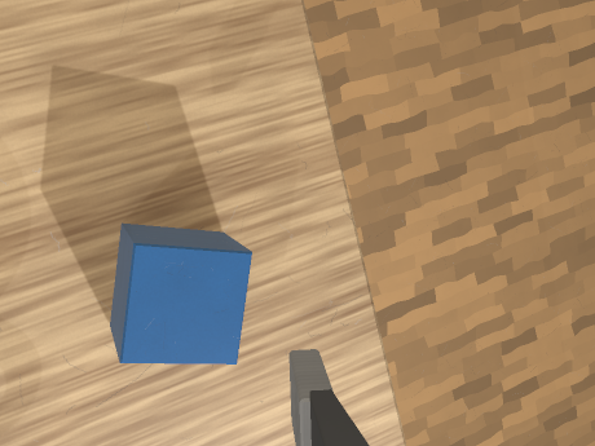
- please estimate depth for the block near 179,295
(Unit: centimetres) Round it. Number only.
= 21
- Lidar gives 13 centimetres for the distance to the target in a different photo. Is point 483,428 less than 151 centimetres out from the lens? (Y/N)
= Y
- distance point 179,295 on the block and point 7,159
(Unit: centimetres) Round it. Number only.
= 8
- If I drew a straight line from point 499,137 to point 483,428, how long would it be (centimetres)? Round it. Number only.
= 54
